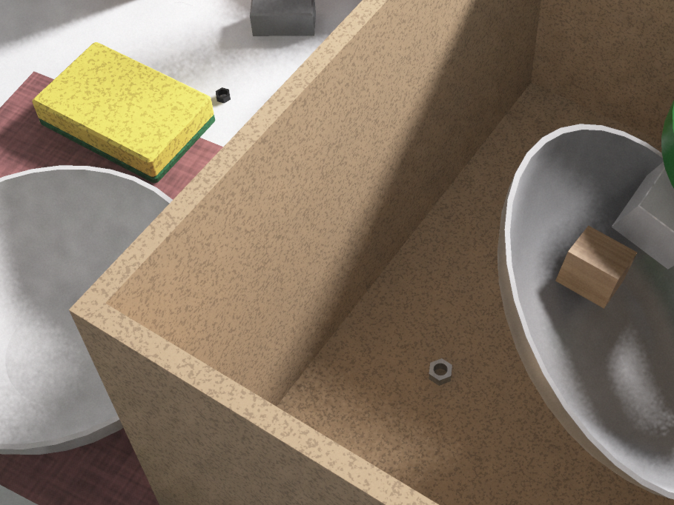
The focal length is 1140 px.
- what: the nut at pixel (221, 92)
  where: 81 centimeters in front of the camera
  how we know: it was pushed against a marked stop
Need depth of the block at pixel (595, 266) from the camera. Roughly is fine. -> 54 centimeters
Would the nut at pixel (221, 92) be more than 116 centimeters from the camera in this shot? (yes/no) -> no
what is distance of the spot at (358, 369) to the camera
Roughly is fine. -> 68 centimeters
